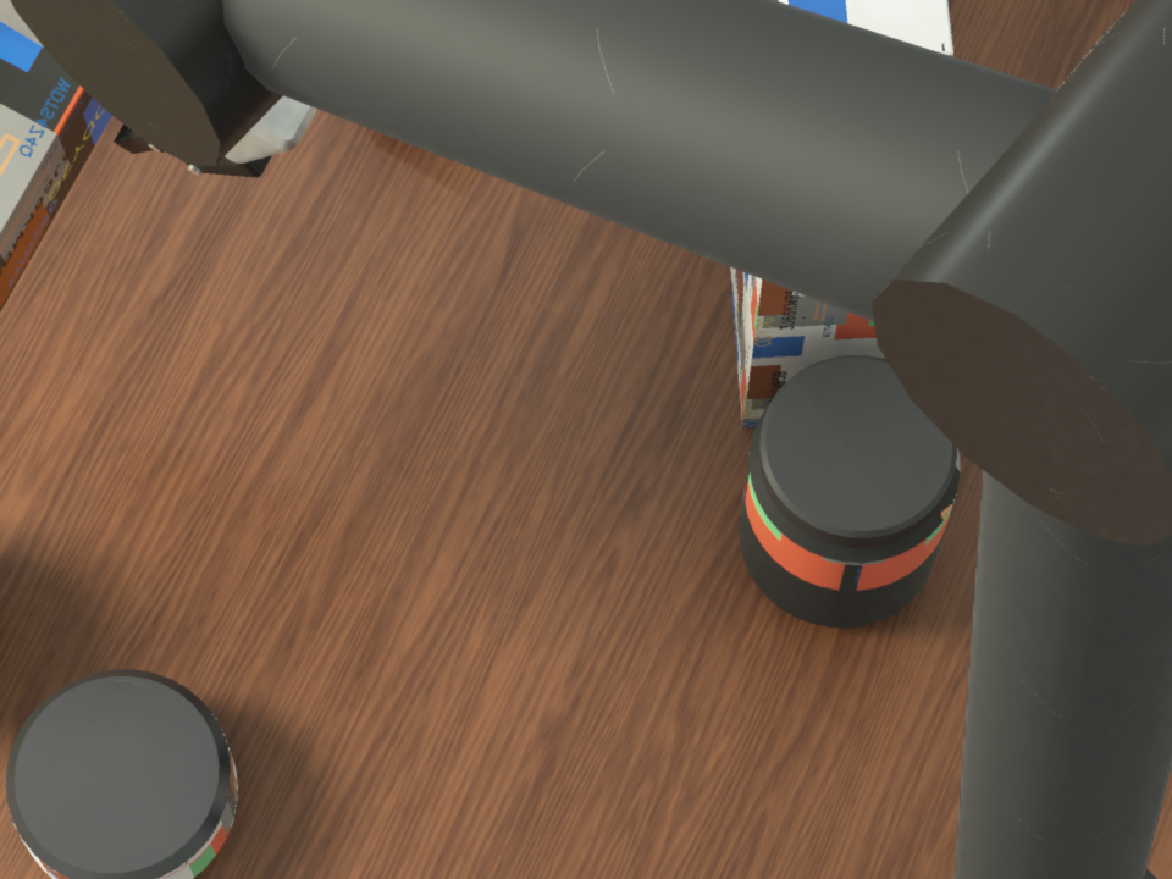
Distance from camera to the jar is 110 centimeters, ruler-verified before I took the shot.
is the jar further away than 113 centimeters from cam No.
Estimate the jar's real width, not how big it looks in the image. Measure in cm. 7 centimeters.
